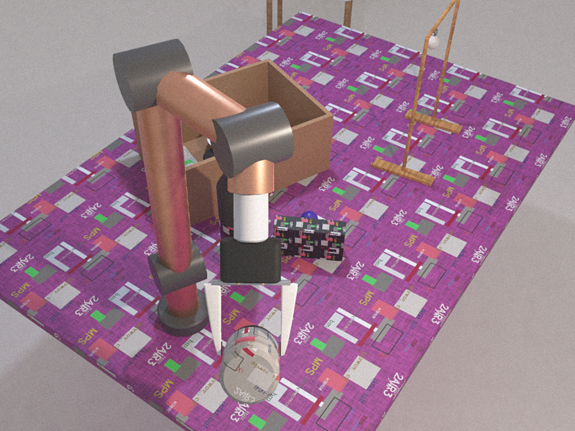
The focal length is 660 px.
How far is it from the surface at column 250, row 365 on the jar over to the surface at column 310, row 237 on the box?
57.4 cm

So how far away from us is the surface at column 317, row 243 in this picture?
144.1 cm

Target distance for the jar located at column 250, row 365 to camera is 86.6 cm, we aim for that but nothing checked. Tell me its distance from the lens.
88.8 cm

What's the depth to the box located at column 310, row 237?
143.1 cm

